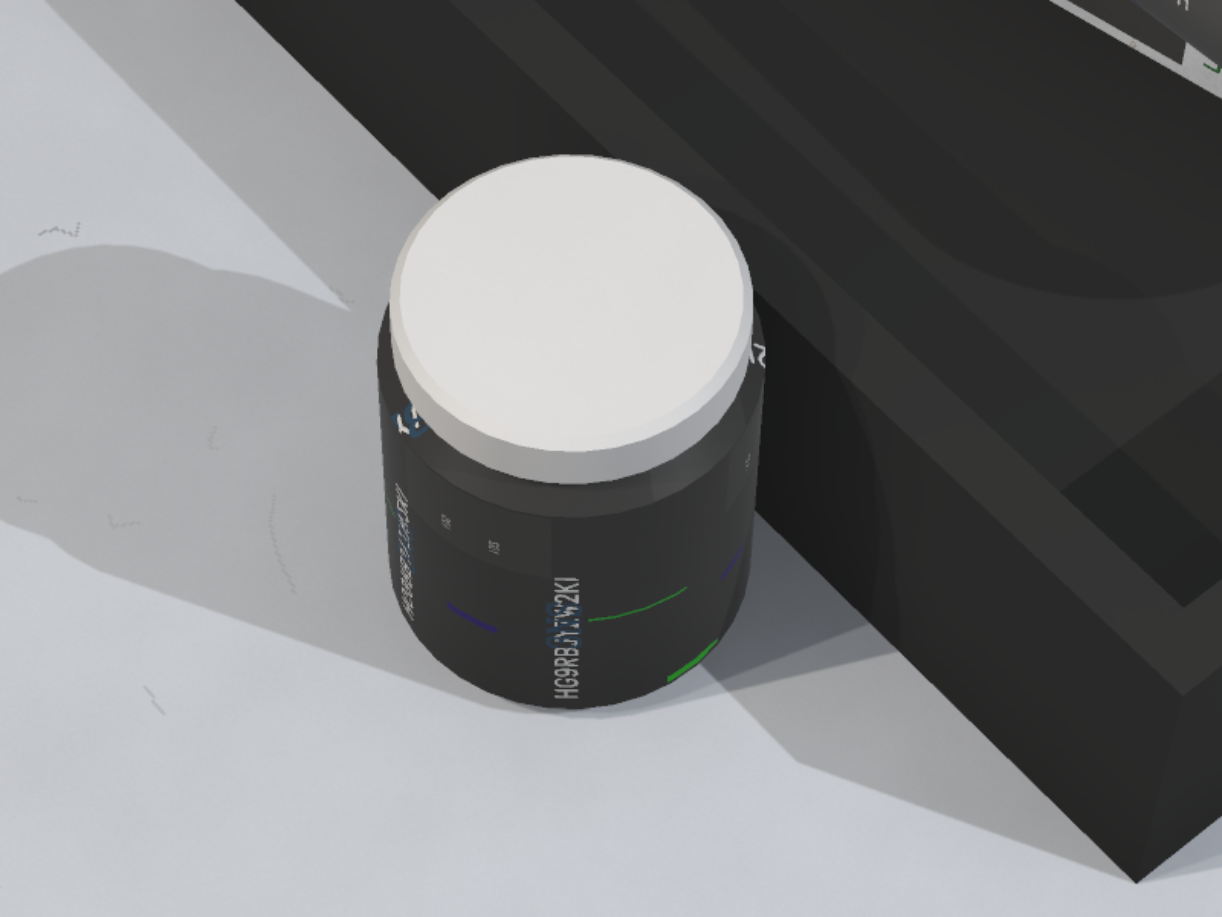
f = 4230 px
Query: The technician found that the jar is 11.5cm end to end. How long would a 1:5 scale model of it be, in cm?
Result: 2.3cm.
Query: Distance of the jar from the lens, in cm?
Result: About 78.3cm.
